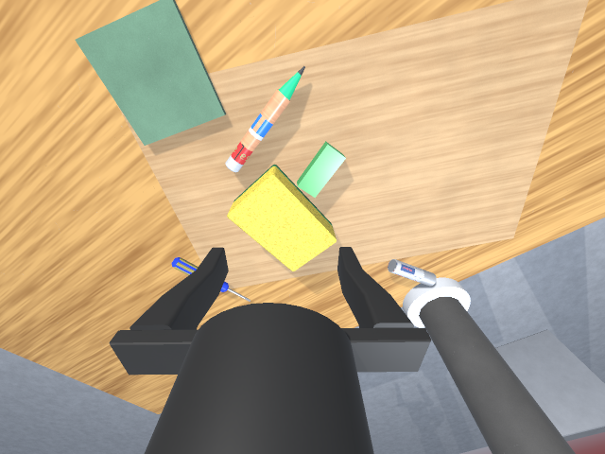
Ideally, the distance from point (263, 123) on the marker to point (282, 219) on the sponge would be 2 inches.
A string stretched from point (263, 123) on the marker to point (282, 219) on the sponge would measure 4 inches.
